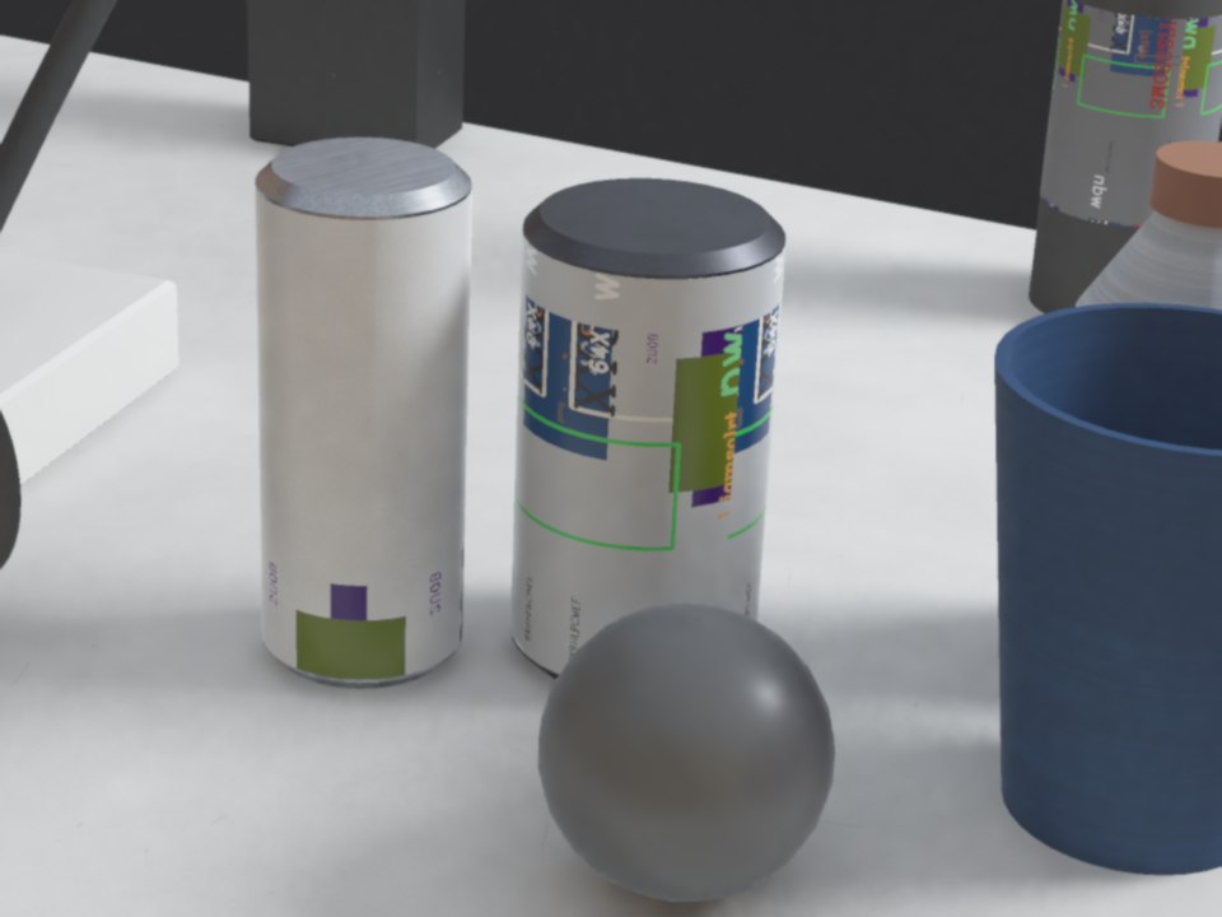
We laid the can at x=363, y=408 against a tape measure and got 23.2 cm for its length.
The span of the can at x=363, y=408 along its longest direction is 23.2 cm.
